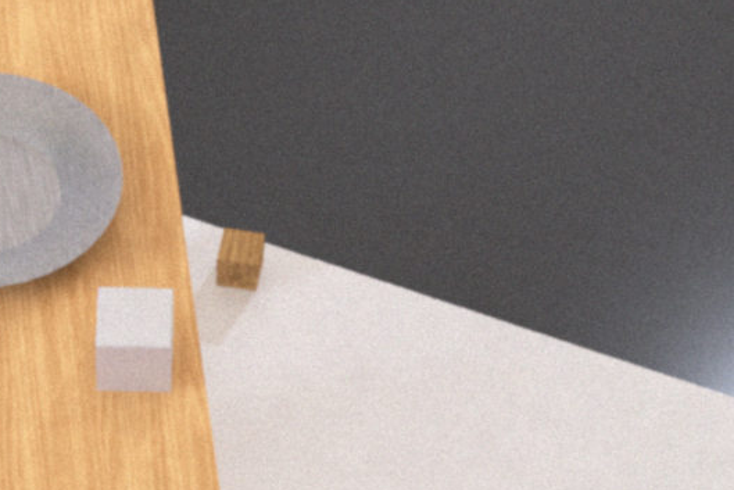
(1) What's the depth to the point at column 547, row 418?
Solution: It's 6.8 feet away.
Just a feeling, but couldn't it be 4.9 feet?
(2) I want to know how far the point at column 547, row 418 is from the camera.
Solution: Its depth is about 6.8 feet.
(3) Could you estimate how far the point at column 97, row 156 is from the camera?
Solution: Maybe 6 feet.
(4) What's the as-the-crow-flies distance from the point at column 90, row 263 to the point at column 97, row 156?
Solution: About 0.2 feet, straight-line.
